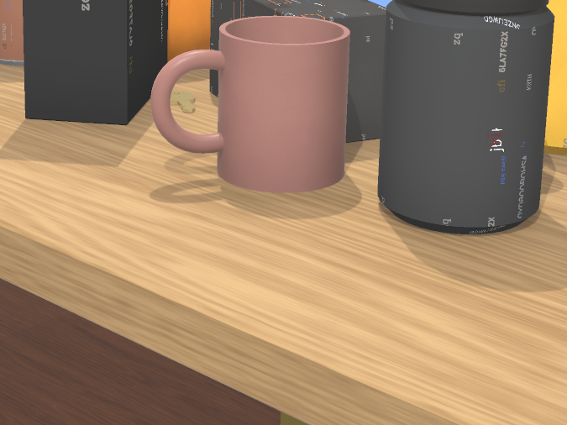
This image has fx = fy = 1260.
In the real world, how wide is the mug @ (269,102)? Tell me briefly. Looks like 9.9 cm.
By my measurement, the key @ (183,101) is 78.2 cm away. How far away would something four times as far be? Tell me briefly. Going by the figure you gave, it's 312.8 cm.
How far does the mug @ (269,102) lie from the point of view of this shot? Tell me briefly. Depth: 62.6 cm.
